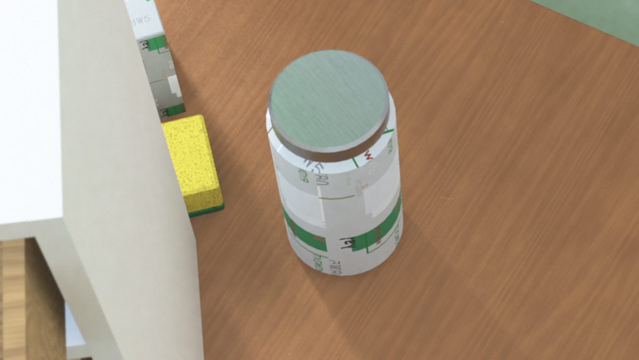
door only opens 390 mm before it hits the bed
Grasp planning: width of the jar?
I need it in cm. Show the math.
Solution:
Depth ≈ 96.9 cm
Edge pixels: (276, 174), (398, 150)
Size in pixels = sqrt((398 - 276)^2 + (174 - 150)^2) = 124 px
Focal length ≈ 1710 px
True size = depth * size in pixels / focal length = 96.9 * 124 / 1710 = 7.0 cm
